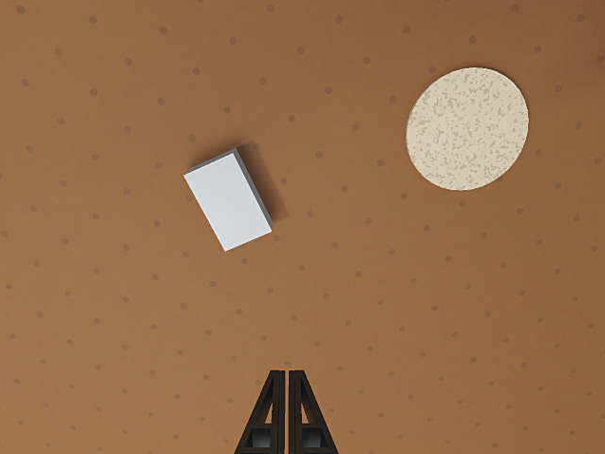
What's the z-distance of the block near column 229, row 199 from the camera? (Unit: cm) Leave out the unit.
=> 35.1
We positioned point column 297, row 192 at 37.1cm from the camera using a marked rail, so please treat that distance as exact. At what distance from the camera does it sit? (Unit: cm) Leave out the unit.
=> 37.1
